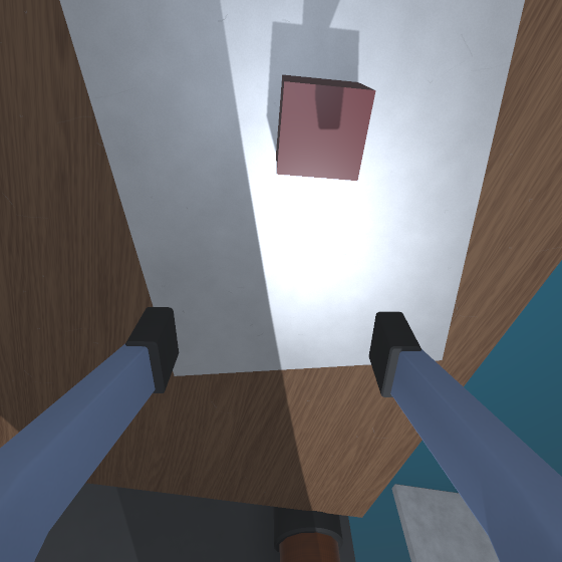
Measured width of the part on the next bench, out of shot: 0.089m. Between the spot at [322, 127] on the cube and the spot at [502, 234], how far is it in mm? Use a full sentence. A straight line from the spot at [322, 127] on the cube to the spot at [502, 234] would be 170 millimetres long.
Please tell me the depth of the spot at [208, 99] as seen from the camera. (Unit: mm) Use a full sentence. The depth of the spot at [208, 99] is 220 millimetres.
